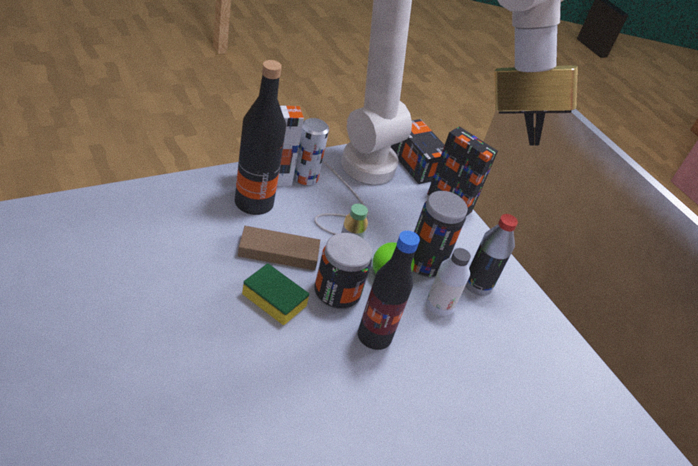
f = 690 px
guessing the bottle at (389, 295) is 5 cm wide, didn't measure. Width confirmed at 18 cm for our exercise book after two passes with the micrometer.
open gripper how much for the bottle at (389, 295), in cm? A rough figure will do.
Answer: 6 cm.
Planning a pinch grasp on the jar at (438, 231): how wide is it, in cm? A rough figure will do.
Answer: 8 cm.
